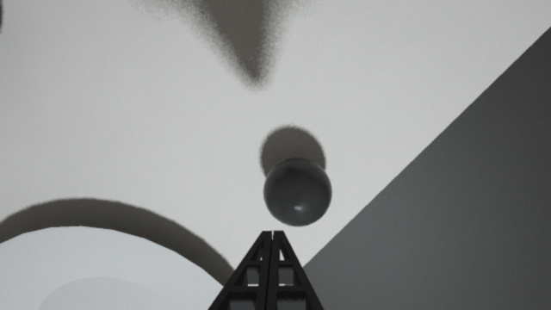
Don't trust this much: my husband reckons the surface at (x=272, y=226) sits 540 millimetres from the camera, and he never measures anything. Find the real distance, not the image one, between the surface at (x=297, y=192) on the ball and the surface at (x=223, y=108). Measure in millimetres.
About 75 millimetres apart.
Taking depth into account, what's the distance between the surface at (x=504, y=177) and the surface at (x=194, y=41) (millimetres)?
approx 216 millimetres
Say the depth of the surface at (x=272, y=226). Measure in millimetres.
About 276 millimetres from the camera.
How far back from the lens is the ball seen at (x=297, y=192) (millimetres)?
Around 221 millimetres.
